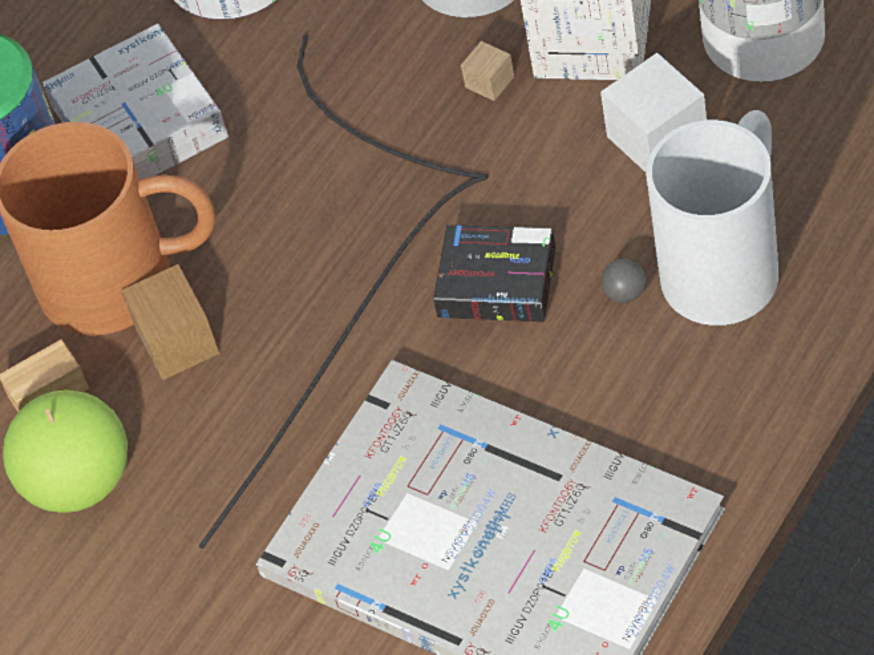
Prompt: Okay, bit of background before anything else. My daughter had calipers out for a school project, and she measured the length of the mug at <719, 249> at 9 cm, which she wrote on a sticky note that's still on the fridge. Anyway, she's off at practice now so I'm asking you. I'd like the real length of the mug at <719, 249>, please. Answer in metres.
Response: 0.09

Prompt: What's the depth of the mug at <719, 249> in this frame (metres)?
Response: 1.21

